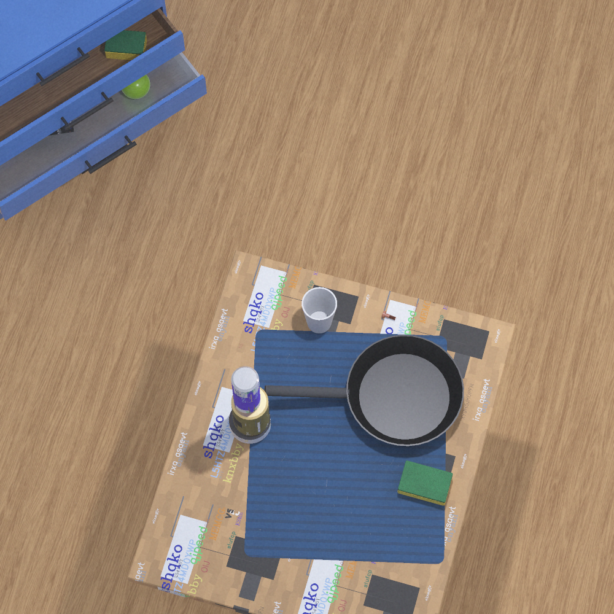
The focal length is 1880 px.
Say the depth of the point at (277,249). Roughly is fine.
roughly 4.9 m

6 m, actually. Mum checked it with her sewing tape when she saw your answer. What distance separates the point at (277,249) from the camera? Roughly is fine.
6 m

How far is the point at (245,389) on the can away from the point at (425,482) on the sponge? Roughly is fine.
roughly 0.6 m

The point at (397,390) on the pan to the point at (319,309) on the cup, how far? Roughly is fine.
roughly 0.3 m

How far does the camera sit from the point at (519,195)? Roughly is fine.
roughly 6.1 m

